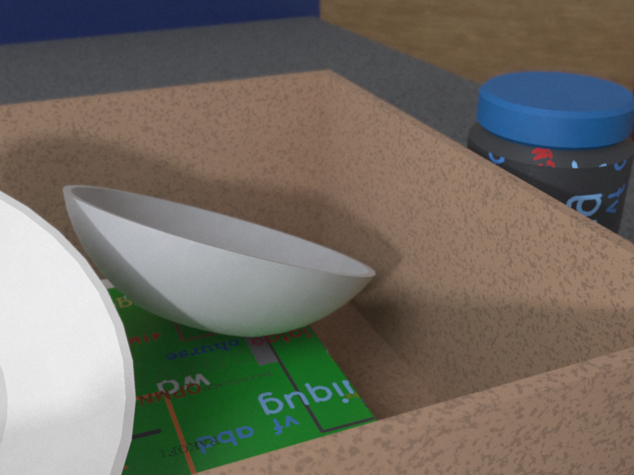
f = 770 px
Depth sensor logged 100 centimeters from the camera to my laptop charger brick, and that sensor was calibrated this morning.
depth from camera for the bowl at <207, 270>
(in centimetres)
25.8 centimeters, roughly.
